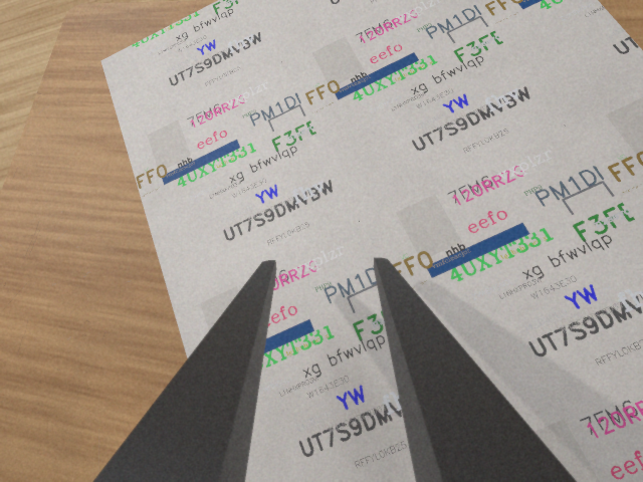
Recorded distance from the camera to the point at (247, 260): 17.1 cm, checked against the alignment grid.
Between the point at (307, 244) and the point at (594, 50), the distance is 15.3 cm.
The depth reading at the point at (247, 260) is 17.1 cm.
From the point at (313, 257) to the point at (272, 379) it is 5.4 cm.
